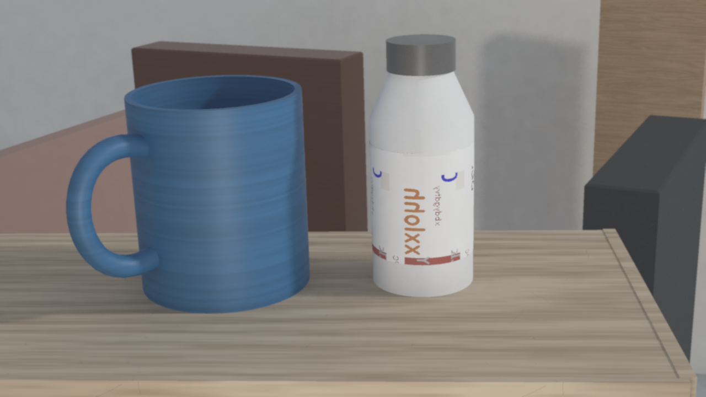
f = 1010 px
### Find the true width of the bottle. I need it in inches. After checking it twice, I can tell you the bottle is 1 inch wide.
1

